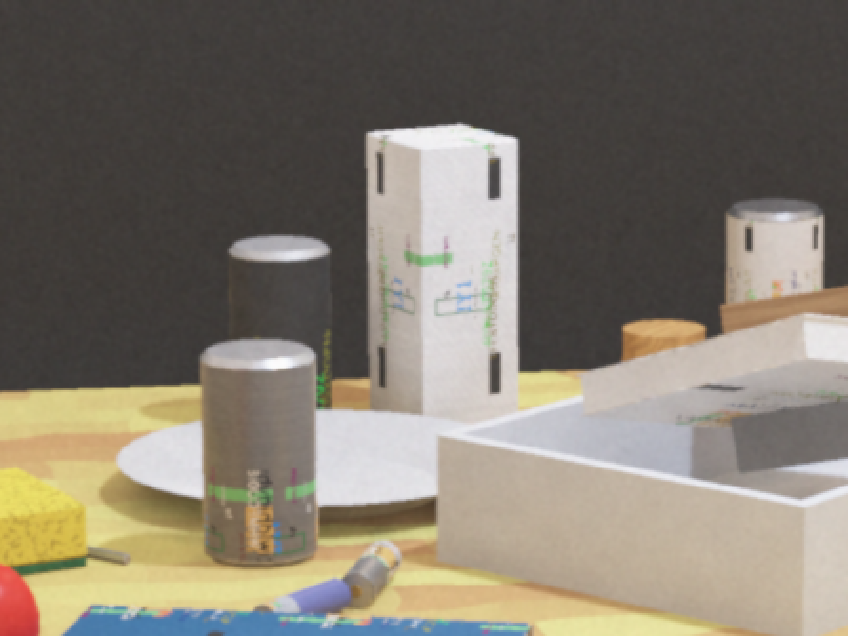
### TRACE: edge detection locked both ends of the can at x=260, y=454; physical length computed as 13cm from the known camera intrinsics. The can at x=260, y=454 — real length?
13cm

